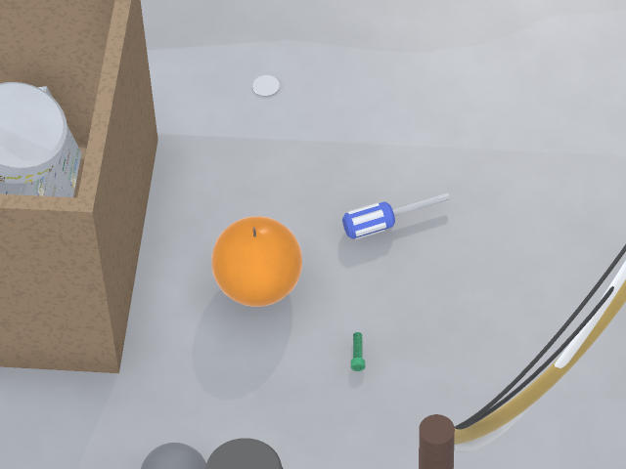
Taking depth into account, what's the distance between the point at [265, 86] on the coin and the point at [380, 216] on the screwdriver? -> 0.2m
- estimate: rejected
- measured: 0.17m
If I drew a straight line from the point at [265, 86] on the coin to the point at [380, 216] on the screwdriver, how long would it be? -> 0.17m
